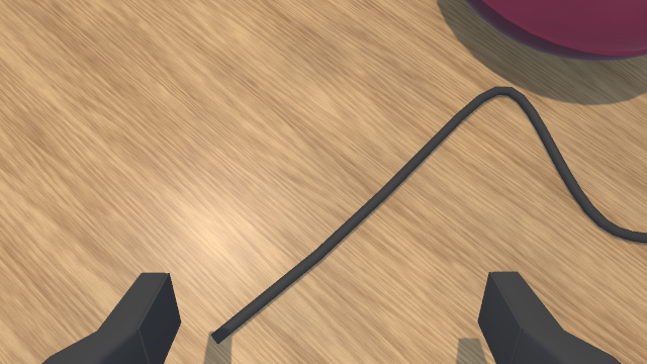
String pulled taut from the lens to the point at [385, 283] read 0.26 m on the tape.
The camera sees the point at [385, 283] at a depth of 0.26 m.
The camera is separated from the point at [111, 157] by 0.27 m.
